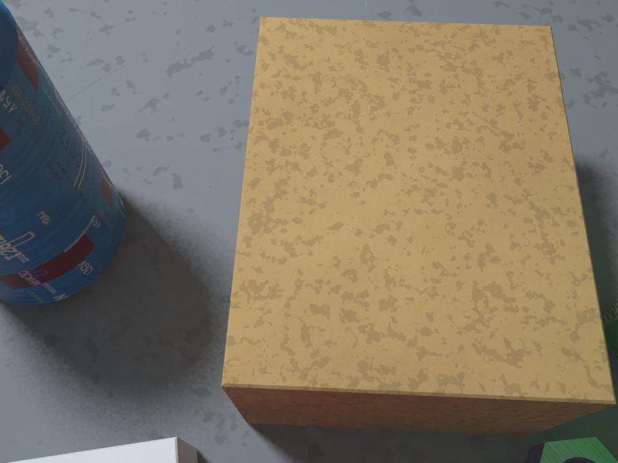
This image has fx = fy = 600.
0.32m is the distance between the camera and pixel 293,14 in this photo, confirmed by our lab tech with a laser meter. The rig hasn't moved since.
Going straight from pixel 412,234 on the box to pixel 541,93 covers 0.072m.
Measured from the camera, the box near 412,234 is 0.182m away.
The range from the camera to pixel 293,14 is 0.32m.
